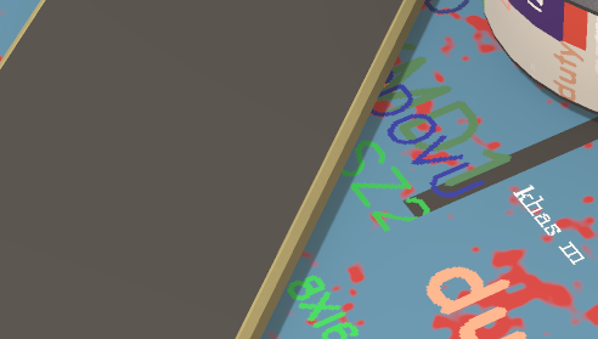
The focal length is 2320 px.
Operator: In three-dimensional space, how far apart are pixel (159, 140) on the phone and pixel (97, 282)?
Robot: 38 mm or so.
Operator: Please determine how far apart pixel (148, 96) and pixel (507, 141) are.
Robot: Somewhere around 72 mm.
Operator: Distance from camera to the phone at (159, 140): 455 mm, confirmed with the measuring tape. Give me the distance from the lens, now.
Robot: The answer is 455 mm.
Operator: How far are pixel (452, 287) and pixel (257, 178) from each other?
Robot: I get 44 mm.
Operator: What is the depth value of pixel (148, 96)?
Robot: The depth is 464 mm.
